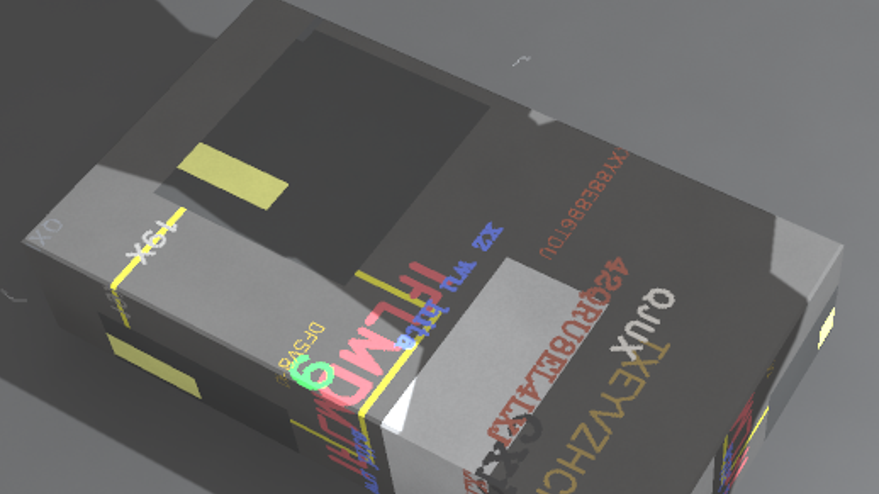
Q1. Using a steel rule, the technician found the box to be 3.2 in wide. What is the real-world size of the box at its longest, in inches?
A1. Around 5.5 in.

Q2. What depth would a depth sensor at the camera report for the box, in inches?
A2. Around 13.2 in.

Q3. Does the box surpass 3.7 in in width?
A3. No.

